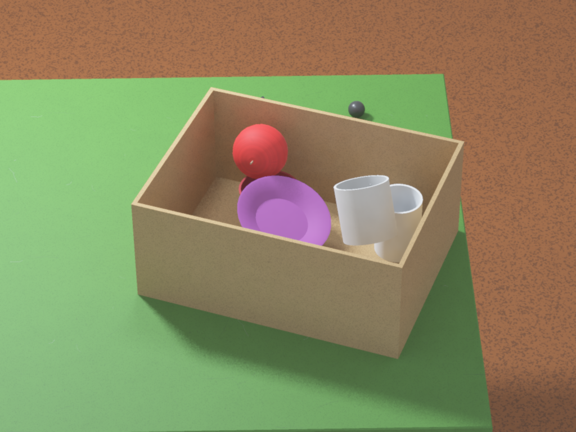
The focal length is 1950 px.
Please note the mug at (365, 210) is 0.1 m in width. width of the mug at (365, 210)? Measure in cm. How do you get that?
Actual span = 10.0 cm (given)
So the width is 10.0 cm.
